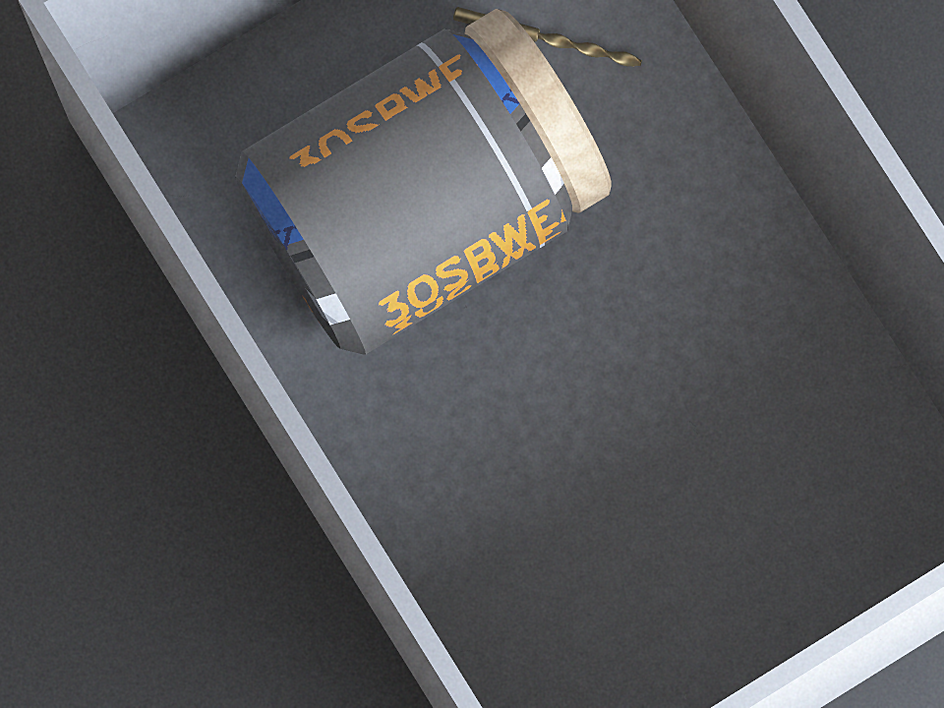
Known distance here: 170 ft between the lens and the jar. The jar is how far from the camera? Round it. I think there's been a mix-up: it looks like 5 ft, not 170 ft.
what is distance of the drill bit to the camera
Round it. approximately 6 ft
